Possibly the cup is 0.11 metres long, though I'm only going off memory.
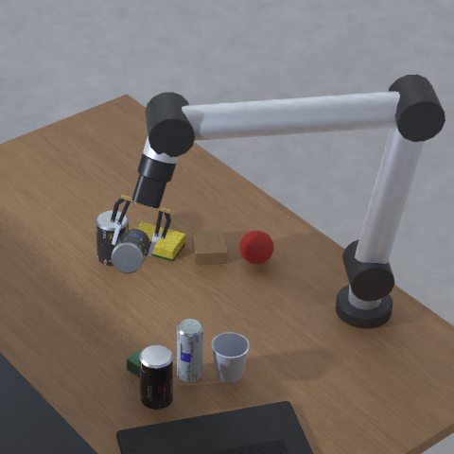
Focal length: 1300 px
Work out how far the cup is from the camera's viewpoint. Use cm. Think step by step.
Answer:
Real size: about 10.2 cm
Opposite edges: (230, 332), (230, 382)
Size in the image = 382 - 332 = 50 px
Depth = focal length * real size / size in the image = 1300 * 10.2 / 50 = 265.2 cm
